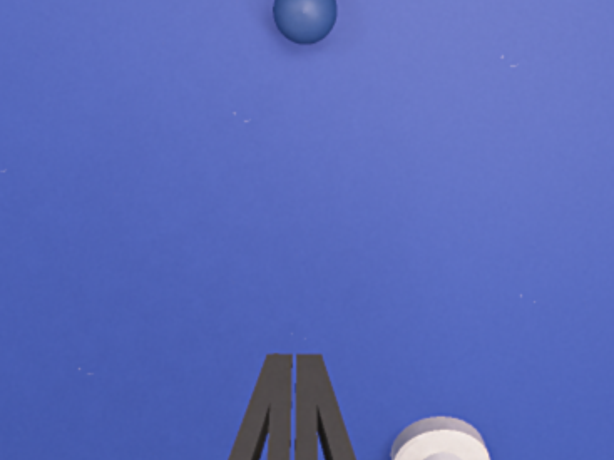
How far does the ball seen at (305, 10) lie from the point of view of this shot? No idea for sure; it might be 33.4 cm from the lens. 33.9 cm.
